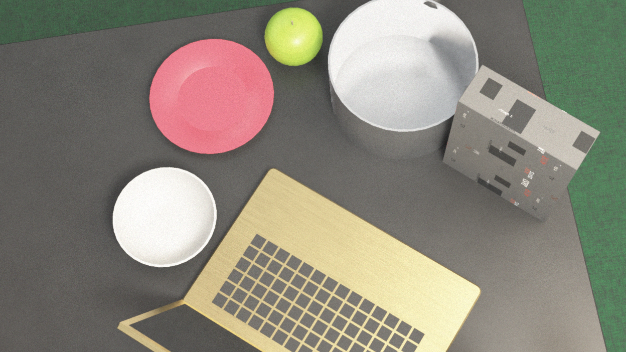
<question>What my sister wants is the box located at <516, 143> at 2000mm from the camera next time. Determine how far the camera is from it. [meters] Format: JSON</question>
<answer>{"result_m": 1.32}</answer>
